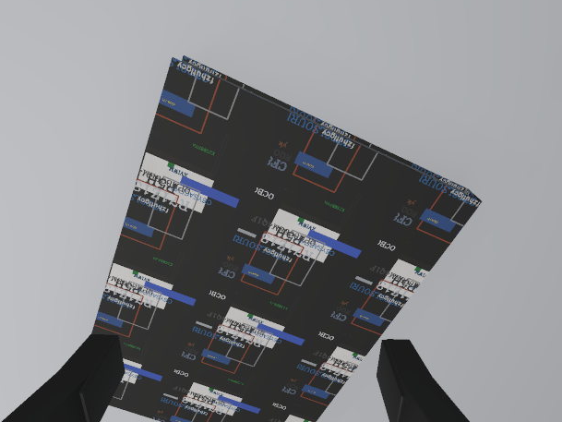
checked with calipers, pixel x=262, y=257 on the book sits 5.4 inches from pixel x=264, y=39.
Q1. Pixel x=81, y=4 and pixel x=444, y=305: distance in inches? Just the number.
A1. 12.6

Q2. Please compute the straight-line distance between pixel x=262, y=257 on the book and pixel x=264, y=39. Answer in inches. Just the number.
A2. 5.4

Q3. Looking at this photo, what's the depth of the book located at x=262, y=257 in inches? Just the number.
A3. 9.9

